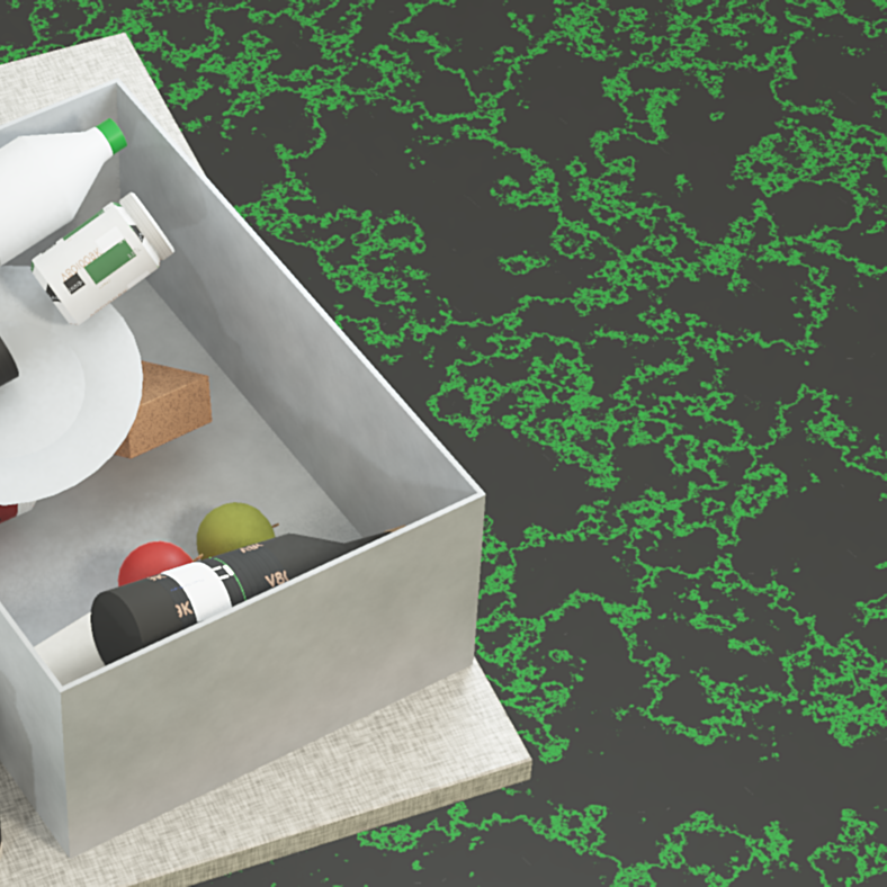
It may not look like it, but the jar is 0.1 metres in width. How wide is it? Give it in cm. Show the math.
Actual span ~ 10.0 cm (your figure)
There's nothing to calculate: the width is 10.0 cm.
